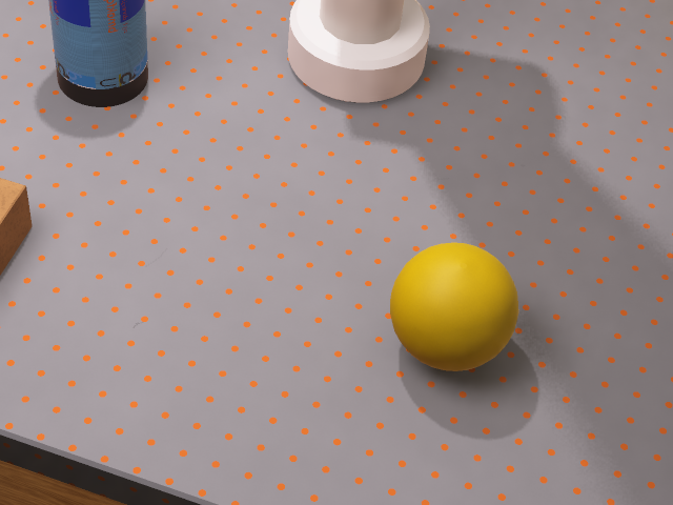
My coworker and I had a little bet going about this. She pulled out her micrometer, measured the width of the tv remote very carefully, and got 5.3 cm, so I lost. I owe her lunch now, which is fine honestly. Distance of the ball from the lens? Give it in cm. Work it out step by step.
Actual size ≈ 6.5 cm
Endpoints: (390, 307), (517, 307)
Size in the image = 517 - 390 = 127 px
Focal length ≈ 1370 px
Distance from the camera = focal length · actual size / size in the image = 1370 · 6.5 / 127 = 70.1 cm
